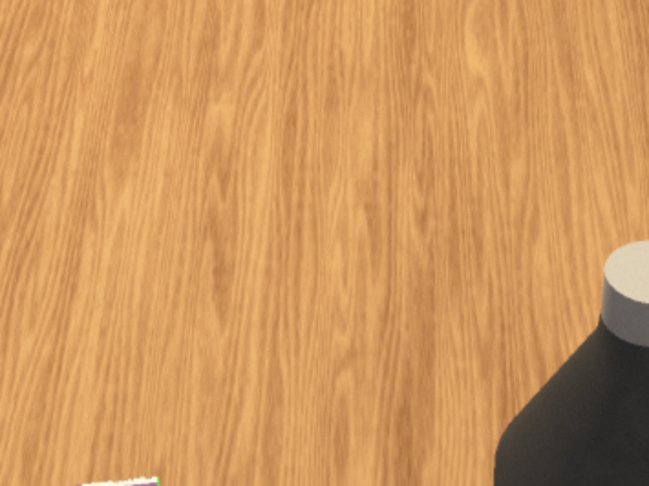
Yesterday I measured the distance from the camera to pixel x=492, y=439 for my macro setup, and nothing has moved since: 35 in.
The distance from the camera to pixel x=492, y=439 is 35 in.
